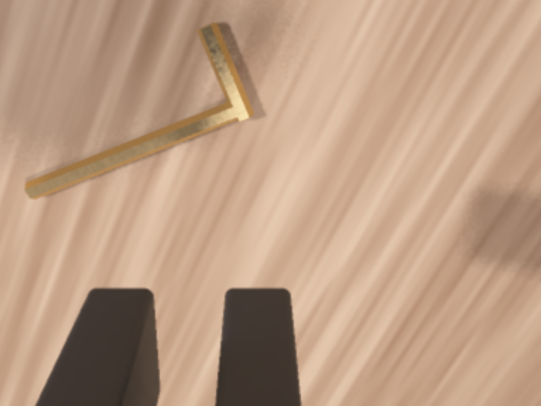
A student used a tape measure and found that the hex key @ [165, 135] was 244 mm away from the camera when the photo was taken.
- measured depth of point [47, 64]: 241 mm
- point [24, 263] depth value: 271 mm
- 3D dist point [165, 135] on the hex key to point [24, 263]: 85 mm
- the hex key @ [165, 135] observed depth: 244 mm
